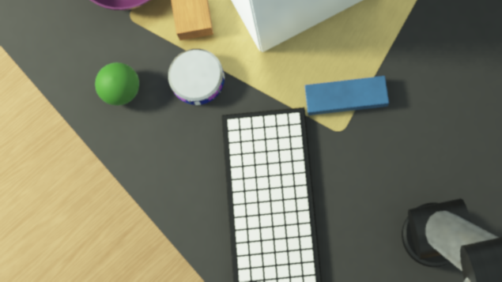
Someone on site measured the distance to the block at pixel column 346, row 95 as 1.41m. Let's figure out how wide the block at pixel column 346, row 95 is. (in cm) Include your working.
Depth = 141.0 cm (given)
Endpoints: (345, 81), (348, 110)
Apparent span = sqrt((348 - 345)^2 + (110 - 81)^2) = 29 px
Focal length: about 900 px
Actual span = depth * apparent span / focal length = 141.0 * 29 / 900 = 4.5 cm
